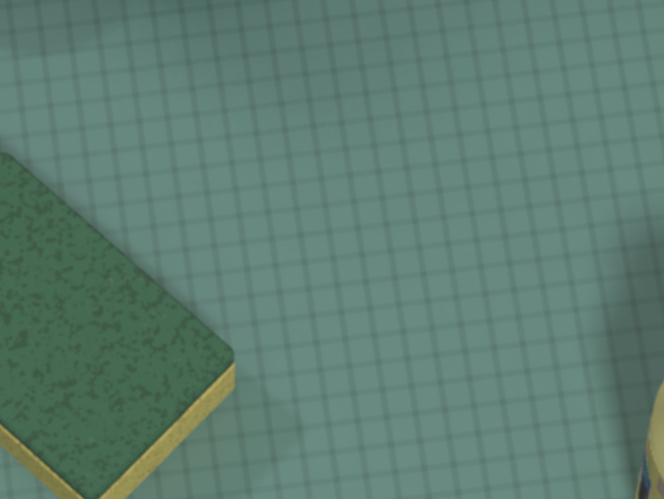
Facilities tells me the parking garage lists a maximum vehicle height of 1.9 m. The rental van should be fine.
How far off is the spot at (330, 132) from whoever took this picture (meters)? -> 1.53 m
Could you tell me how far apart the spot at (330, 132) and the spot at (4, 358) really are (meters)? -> 0.13 m
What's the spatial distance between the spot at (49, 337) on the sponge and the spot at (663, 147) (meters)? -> 0.21 m
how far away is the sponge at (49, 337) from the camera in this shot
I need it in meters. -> 1.47 m
